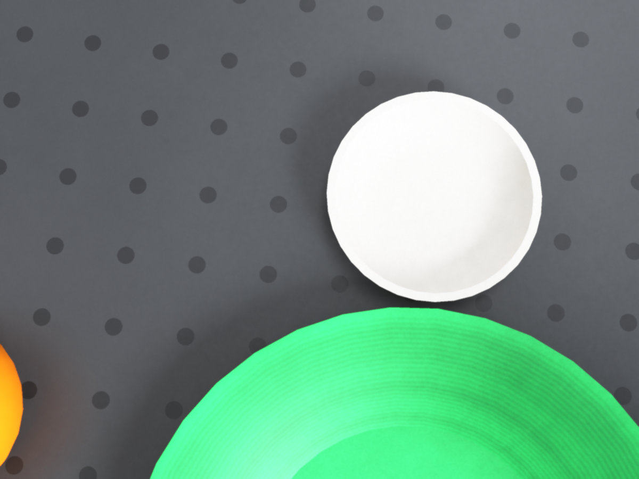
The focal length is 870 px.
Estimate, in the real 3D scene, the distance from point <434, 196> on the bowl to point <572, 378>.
0.084 m
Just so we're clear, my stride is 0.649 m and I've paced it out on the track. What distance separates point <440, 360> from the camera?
0.313 m
